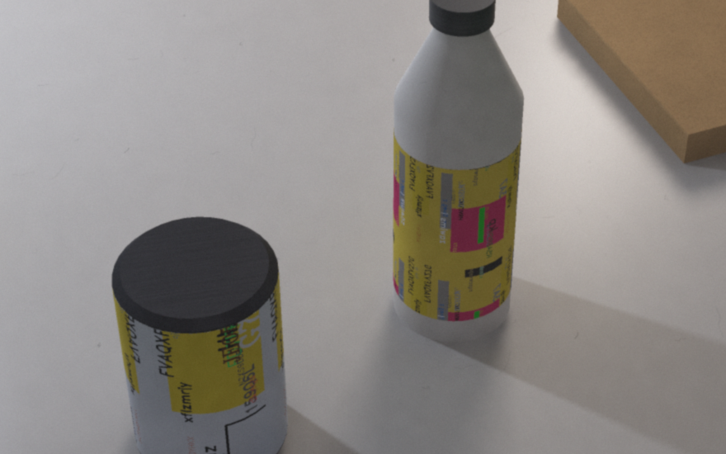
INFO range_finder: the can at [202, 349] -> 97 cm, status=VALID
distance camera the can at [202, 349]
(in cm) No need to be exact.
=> 97 cm.
